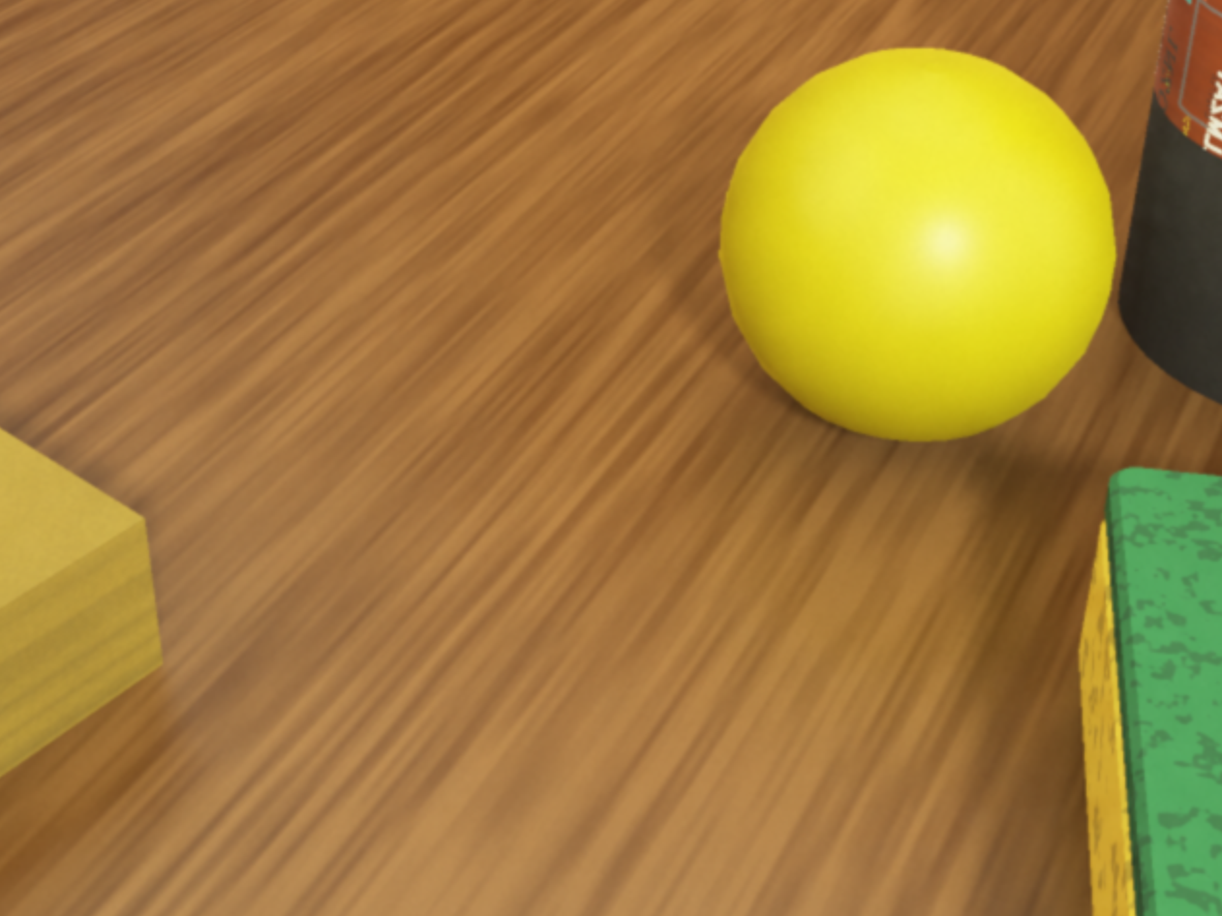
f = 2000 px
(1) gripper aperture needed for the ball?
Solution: 5.4 cm.
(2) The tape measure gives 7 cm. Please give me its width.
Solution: 7 cm.
